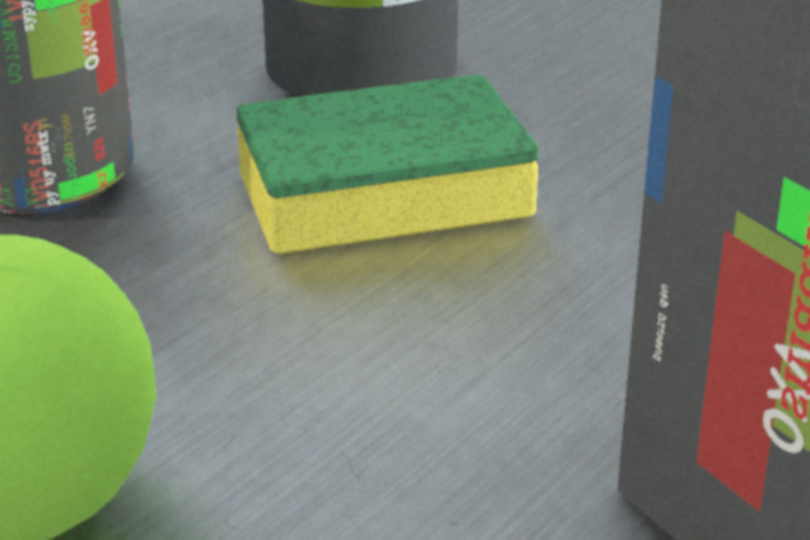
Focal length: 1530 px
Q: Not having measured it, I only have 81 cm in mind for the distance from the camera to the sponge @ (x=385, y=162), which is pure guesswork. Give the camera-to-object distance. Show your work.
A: True size ≈ 9.6 cm
Edge pixels: (244, 181), (533, 140)
Size in the image = √((533 - 244)² + (181 - 140)²) = 292 px
Distance = focal length × true size / size in the image = 1530 × 9.6 / 292 = 50.3 cm
